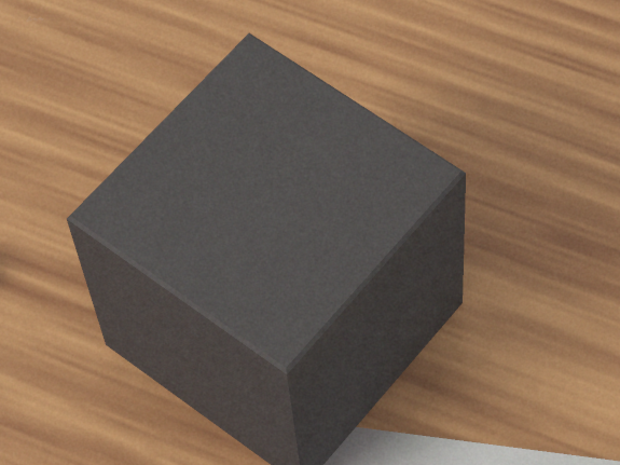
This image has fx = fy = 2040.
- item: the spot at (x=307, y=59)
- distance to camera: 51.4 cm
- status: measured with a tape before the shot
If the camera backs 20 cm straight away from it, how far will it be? 71.4 cm
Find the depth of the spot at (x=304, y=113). 43.3 cm
